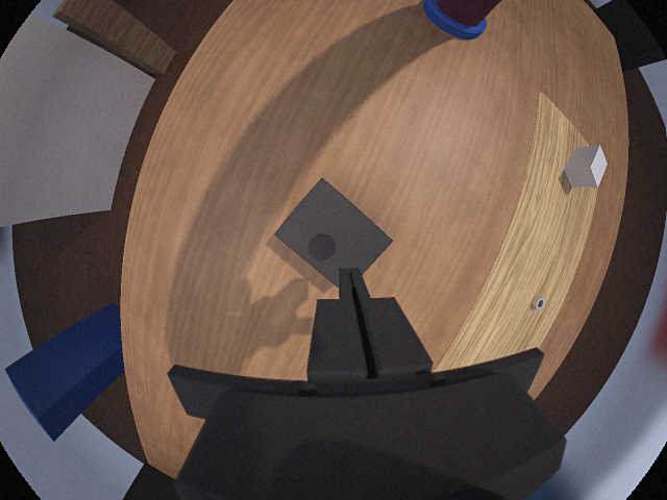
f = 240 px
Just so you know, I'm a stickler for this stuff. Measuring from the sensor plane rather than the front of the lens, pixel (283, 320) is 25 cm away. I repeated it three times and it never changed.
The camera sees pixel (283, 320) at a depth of 25 cm.
